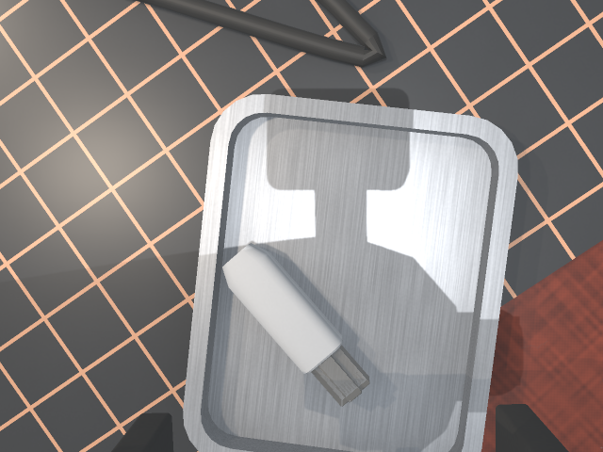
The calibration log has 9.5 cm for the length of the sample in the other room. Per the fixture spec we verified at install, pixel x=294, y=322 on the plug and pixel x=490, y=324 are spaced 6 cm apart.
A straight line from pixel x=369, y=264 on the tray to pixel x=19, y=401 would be 13 cm long.
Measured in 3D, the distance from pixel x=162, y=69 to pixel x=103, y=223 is 6 cm.
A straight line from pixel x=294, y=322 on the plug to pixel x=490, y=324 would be 6 cm long.
